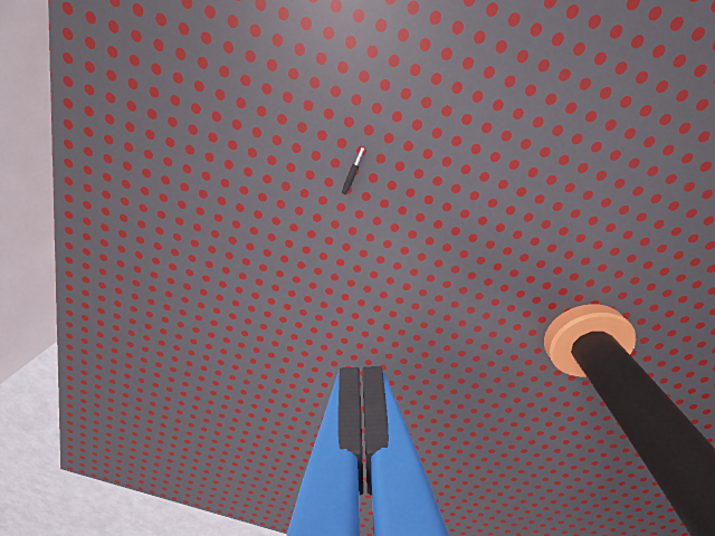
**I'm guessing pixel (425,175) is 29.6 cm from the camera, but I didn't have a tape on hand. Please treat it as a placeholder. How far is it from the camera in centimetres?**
35cm

